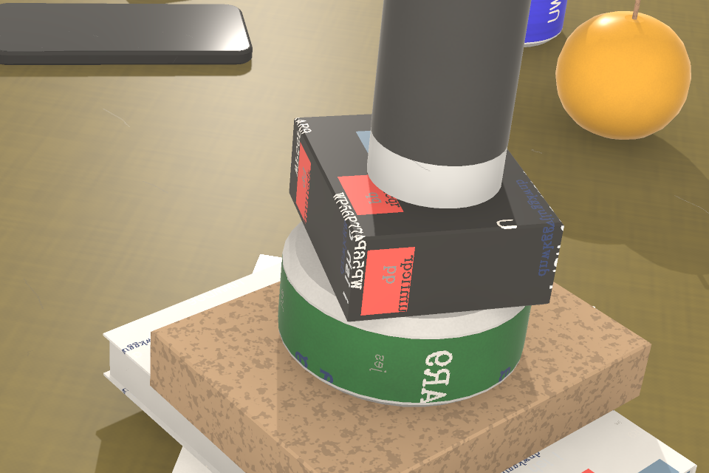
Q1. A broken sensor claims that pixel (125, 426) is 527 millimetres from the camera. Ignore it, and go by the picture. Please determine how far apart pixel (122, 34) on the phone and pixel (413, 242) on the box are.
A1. About 414 millimetres

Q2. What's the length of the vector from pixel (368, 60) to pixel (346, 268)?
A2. About 397 millimetres

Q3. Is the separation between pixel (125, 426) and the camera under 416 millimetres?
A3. No

